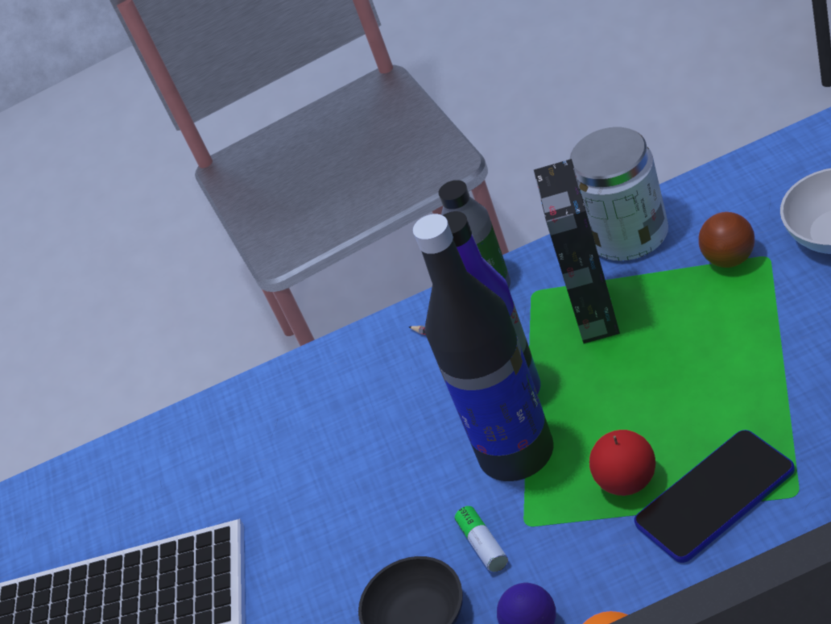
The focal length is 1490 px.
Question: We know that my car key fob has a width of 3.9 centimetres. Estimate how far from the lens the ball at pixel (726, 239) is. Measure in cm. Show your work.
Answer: Real size: about 5.5 cm
Edge pixels: (706, 259), (746, 220)
Apparent size = sqrt((746 - 706)^2 + (259 - 220)^2) = 56 px
Distance = focal length * real size / apparent size = 1490 * 5.5 / 56 = 146.3 cm
